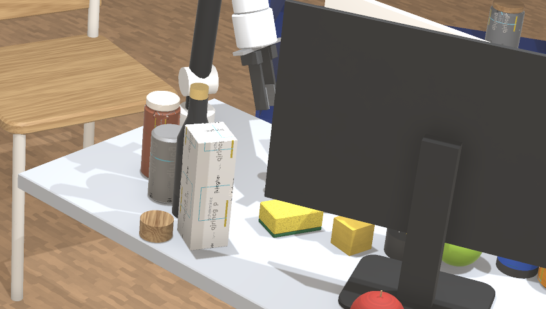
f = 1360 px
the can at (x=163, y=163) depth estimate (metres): 2.25
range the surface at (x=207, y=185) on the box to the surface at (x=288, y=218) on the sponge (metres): 0.17
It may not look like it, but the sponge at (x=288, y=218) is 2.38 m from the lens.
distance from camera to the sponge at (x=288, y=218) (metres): 2.38
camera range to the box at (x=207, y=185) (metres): 2.27
